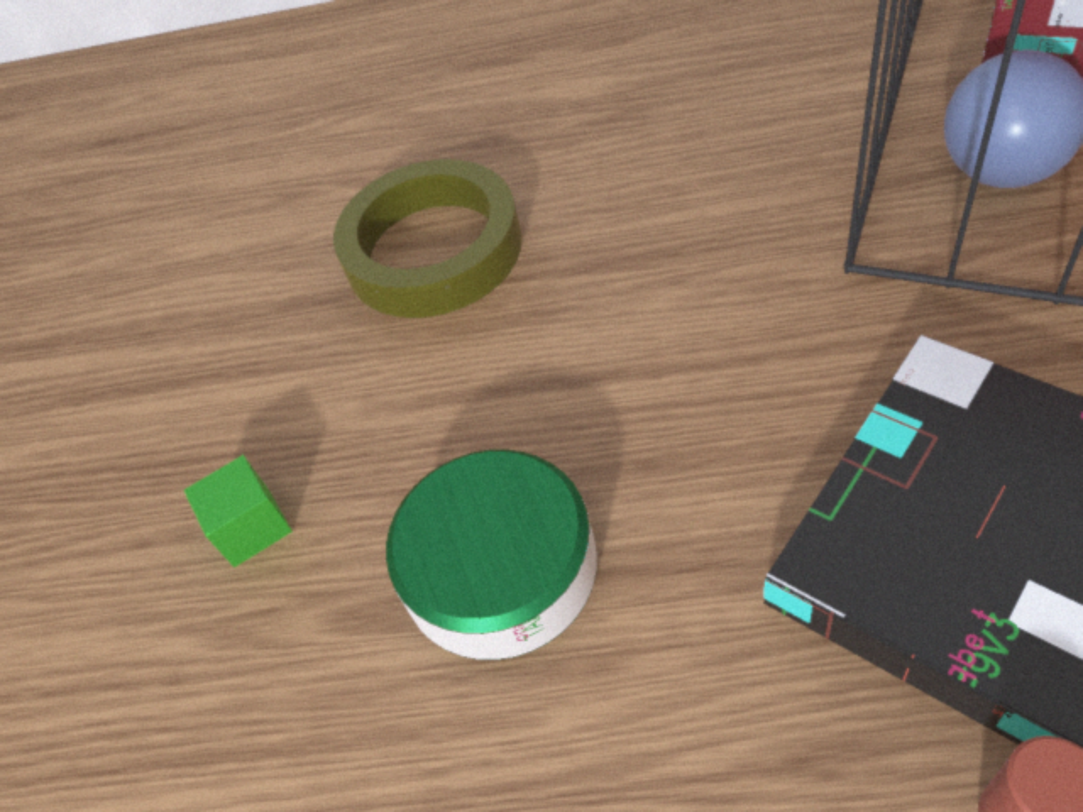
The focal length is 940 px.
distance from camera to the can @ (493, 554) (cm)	37
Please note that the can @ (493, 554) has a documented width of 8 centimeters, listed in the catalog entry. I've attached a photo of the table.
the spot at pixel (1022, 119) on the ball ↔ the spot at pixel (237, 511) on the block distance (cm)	40
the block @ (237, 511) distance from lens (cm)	41
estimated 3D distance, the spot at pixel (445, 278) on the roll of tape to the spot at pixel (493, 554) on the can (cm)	17
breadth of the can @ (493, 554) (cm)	8
